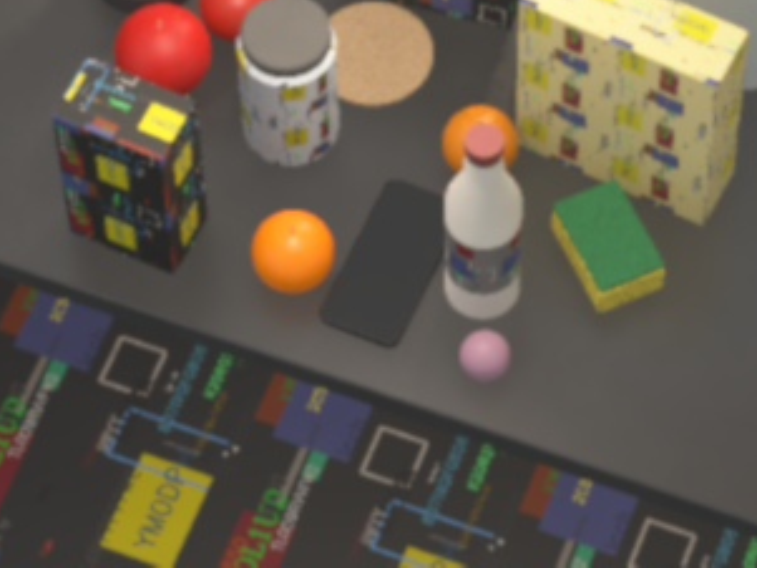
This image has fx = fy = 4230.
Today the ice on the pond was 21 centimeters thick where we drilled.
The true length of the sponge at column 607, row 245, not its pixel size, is 10 centimeters.
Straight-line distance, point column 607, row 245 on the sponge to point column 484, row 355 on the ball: 14 centimeters.
